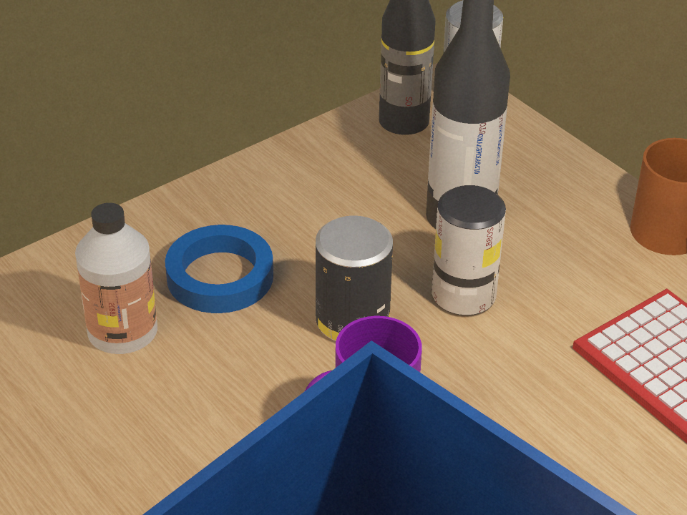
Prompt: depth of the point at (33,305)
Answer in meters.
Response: 1.45 m

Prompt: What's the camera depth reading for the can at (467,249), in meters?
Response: 1.38 m

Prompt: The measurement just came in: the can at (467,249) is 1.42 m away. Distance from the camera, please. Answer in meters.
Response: 1.42 m

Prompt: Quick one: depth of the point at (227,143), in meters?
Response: 2.87 m

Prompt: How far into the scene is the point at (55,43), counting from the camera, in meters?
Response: 3.14 m

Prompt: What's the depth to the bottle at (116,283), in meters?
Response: 1.38 m

